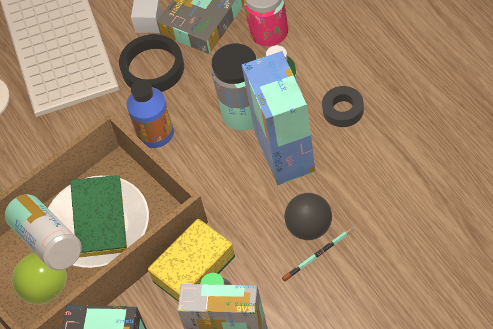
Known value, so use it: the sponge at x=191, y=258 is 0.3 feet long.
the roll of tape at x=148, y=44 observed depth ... 5.3 feet.
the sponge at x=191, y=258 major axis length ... 0.3 feet.
